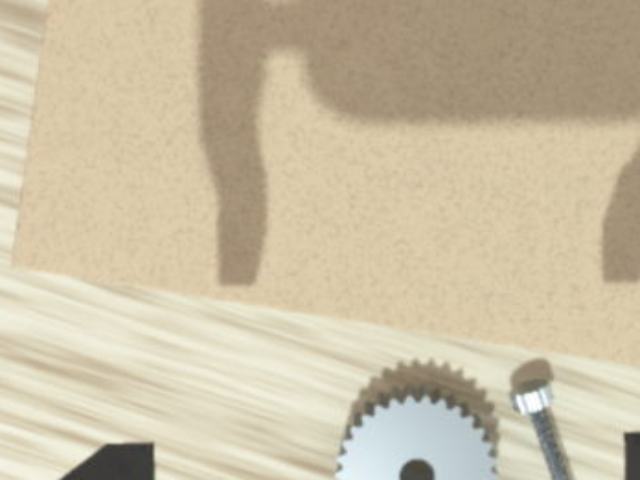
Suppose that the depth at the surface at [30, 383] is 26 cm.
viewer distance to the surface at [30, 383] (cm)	26
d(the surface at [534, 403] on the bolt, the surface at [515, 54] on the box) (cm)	11
